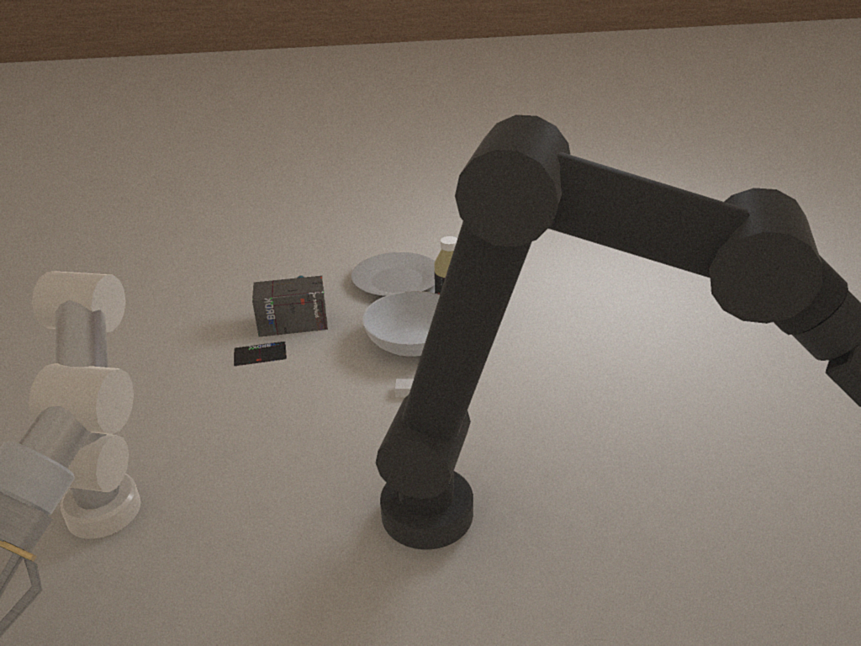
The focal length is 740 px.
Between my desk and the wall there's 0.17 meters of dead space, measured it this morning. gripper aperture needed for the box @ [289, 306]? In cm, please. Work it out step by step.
Depth: about 125.0 cm
Edge pixels: (254, 309), (325, 302)
Span in pixels = sqrt((325 - 254)^2 + (309 - 302)^2) = 71 px
Actual span = depth * span in pixels / focal length = 125.0 * 71 / 740 = 12.0 cm
